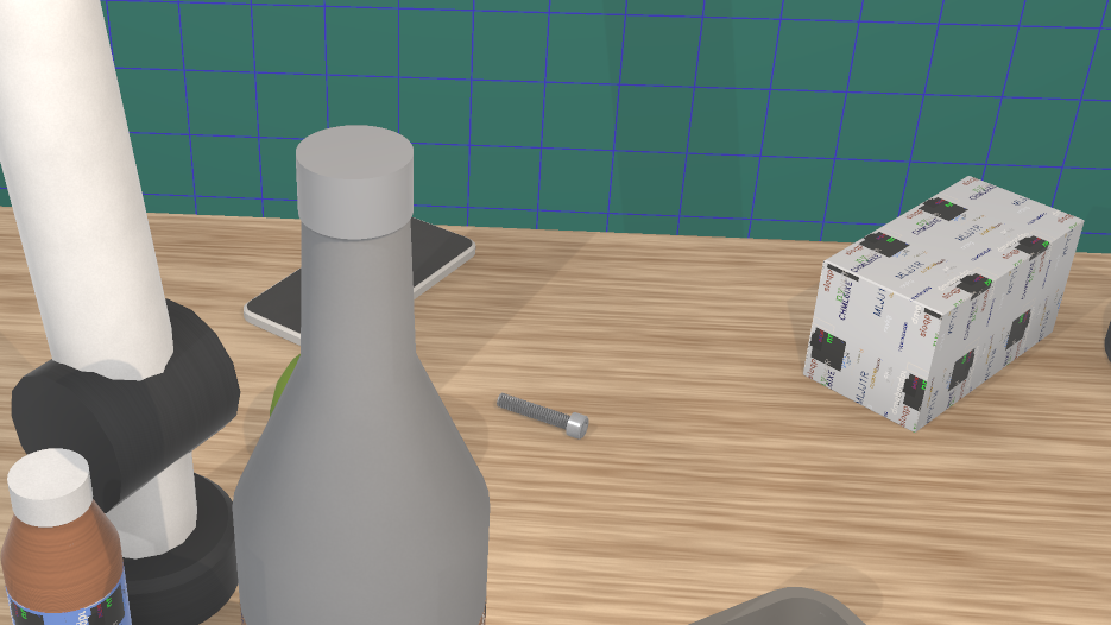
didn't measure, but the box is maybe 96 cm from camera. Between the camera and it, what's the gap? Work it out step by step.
True size ≈ 9.8 cm
Endpoints: (889, 223), (997, 371)
Size in pixels = √((997 - 889)² + (371 - 223)²) = 183 px
Focal length ≈ 1510 px
Distance from the camera = focal length × true size / size in pixels = 1510 × 9.8 / 183 = 80.9 cm
